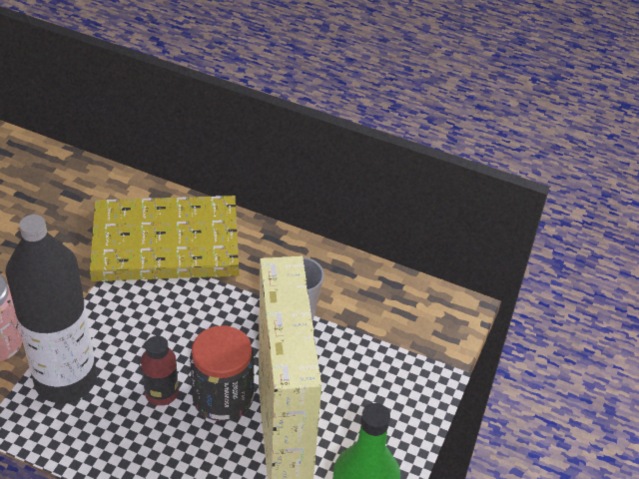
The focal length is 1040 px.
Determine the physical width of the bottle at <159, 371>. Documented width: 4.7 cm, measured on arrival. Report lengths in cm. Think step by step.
True size ≈ 4.7 cm, as given
Answer: 4.7 cm
